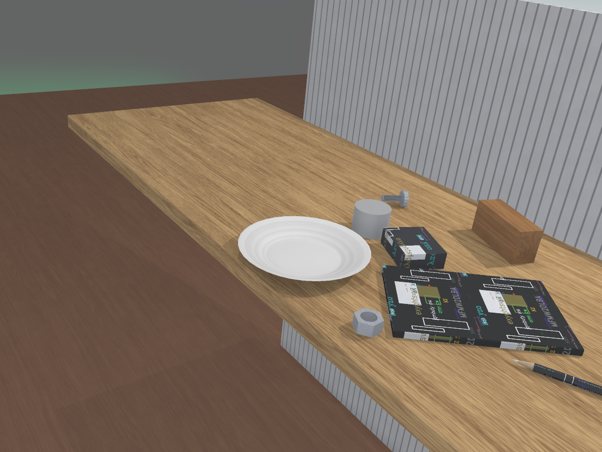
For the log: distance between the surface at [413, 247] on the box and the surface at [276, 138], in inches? 22.4 inches
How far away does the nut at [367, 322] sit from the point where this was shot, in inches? 27 inches
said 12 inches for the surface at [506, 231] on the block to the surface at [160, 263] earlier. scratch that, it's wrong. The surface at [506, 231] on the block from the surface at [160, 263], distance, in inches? 75.5 inches
